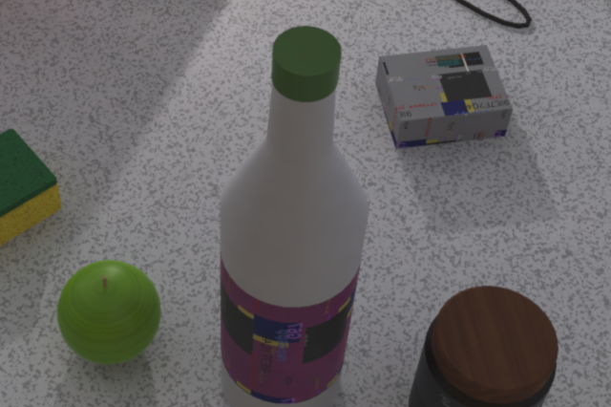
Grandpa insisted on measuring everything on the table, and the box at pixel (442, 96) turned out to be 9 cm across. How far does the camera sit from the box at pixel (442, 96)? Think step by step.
Actual span = 9.0 cm (from the question)
Edges: (382, 103), (504, 89)
Apparent span = √((504 - 382)² + (103 - 89)²) = 123 px
Focal length ≈ 1130 px
Distance from the camera = focal length · actual span / apparent span = 1130 · 9.0 / 123 = 82.7 cm
